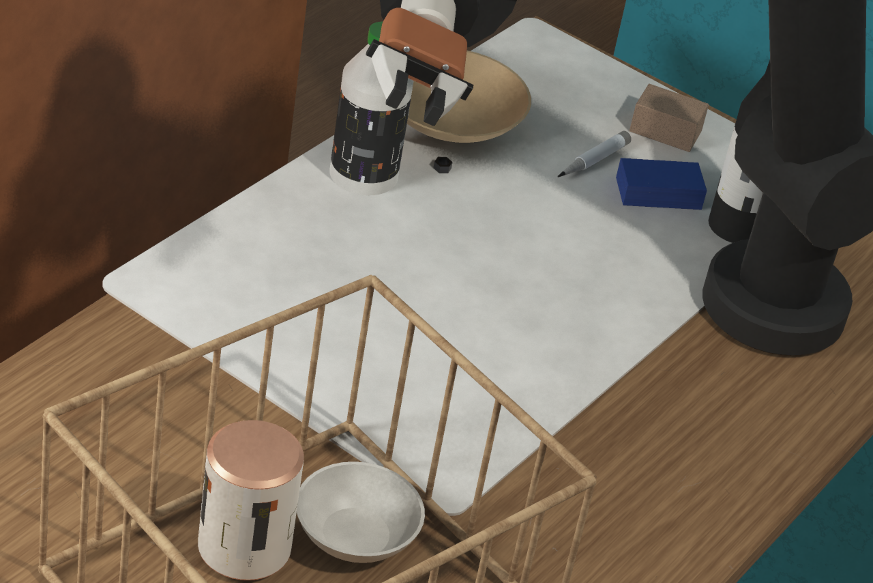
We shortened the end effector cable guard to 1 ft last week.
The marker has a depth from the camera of 7 ft.
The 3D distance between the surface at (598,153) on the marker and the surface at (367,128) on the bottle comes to 1 ft.
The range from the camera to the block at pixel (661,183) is 7 ft.
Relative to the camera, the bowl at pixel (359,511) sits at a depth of 6 ft.
